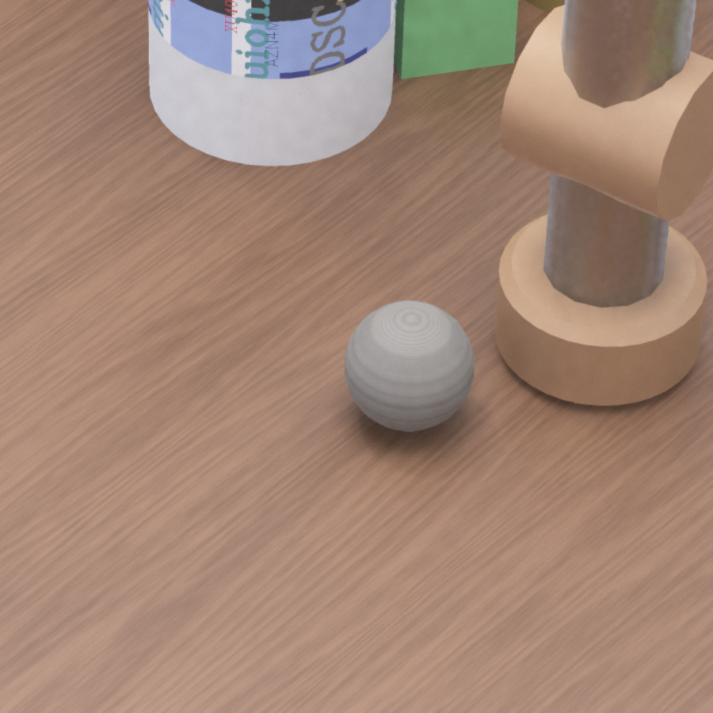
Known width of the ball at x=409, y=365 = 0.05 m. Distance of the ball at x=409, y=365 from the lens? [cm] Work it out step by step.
Actual size = 5.0 cm (as stated)
Opposite edges: (345, 365), (474, 365)
Size in the image = 474 − 345 = 129 px
Focal length ≈ 3990 px
Depth = focal length × actual size ÷ size in the image = 3990 × 5.0 ÷ 129 = 154.7 cm
